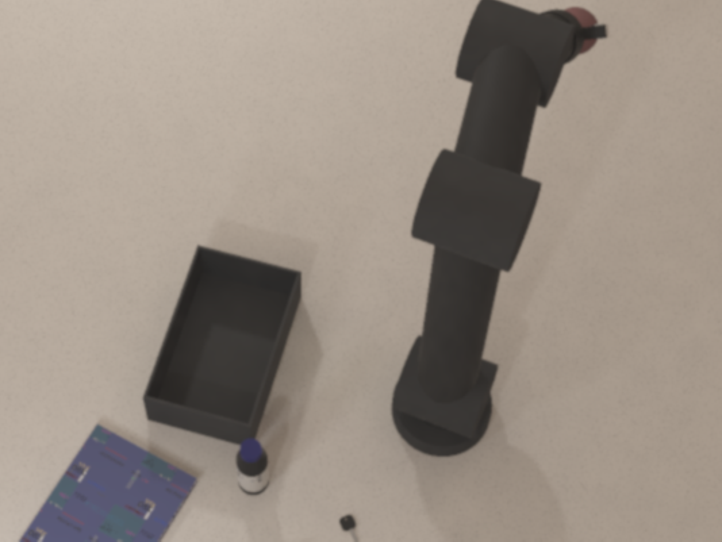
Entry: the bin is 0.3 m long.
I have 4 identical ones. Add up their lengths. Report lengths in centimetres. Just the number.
120
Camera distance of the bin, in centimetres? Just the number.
289
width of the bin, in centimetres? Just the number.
19
